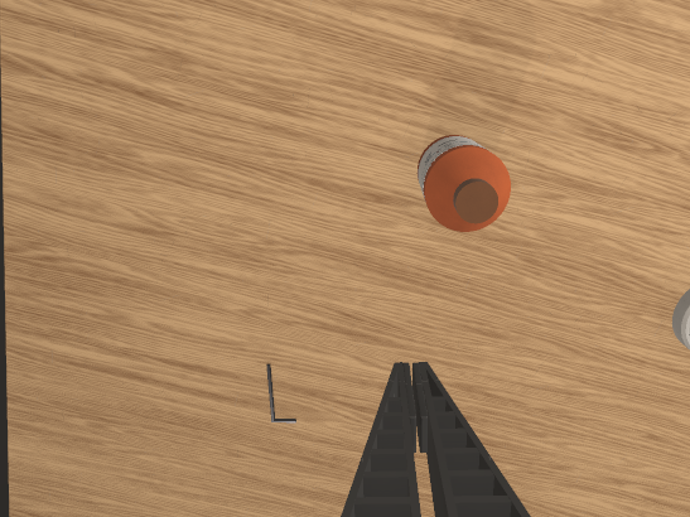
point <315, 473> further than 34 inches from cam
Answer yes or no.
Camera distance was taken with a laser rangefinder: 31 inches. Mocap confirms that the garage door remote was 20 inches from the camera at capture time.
No.
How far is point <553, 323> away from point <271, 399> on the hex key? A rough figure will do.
17 inches.
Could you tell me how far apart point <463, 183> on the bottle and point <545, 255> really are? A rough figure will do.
10 inches.
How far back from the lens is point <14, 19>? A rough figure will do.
23 inches.
